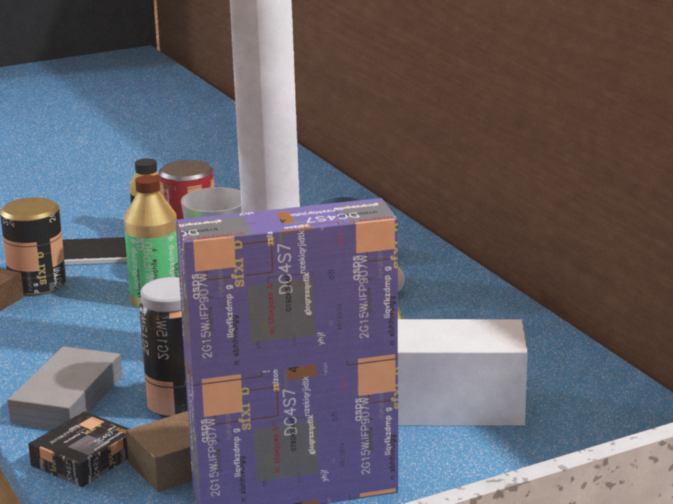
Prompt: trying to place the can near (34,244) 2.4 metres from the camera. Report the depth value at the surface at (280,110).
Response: about 1.62 metres

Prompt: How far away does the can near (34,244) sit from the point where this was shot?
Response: about 1.92 metres

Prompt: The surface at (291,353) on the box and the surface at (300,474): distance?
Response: about 0.13 metres

